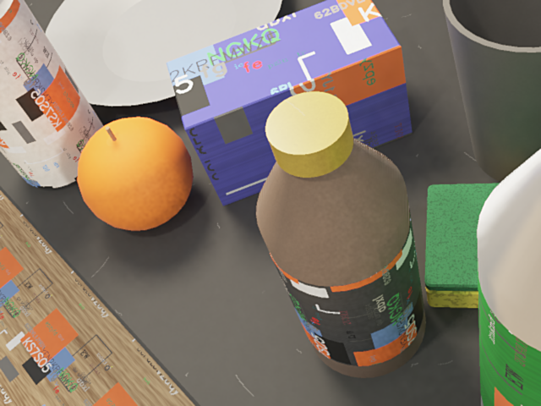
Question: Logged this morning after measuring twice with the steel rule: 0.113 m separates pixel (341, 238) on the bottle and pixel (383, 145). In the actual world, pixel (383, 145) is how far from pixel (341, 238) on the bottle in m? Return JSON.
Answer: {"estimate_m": 0.113}

